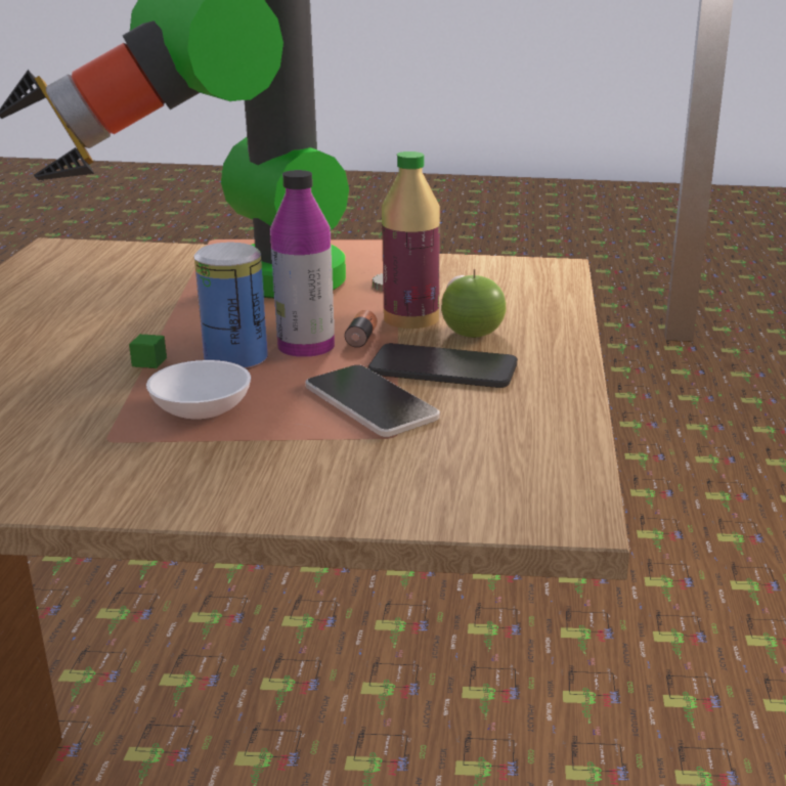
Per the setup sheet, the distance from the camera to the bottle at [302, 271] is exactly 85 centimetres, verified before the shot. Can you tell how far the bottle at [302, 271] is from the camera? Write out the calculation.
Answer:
Depth: about 85.0 cm (from the question)
There's nothing to calculate: the depth is 85.0 cm.
